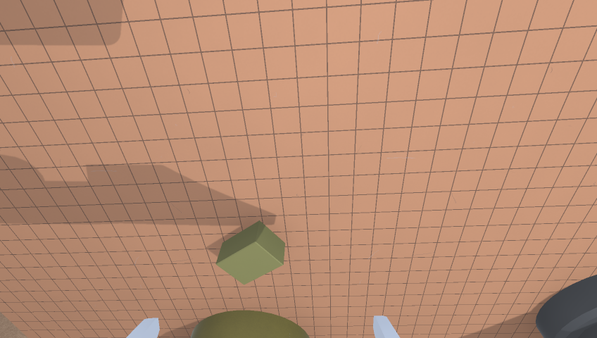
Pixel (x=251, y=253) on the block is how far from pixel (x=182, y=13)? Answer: 11.6cm
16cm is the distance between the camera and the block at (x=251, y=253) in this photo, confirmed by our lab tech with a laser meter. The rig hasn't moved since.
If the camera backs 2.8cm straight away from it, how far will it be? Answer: 18.8cm
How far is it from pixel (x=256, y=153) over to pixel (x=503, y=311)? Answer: 21.1cm
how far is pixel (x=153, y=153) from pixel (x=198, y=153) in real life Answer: 2.2cm
